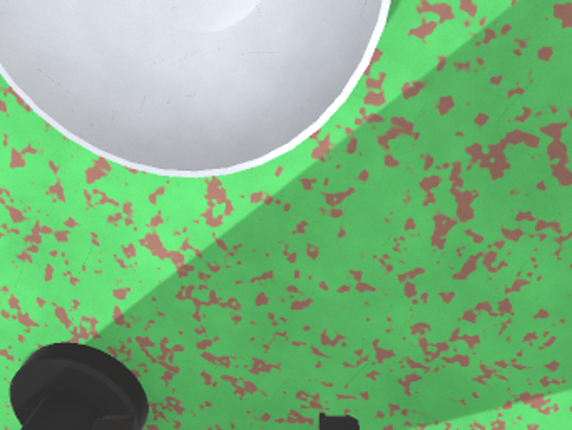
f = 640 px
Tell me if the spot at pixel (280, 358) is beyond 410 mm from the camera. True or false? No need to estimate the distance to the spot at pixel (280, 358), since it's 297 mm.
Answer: False
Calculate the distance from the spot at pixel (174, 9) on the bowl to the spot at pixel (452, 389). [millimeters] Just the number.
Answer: 197
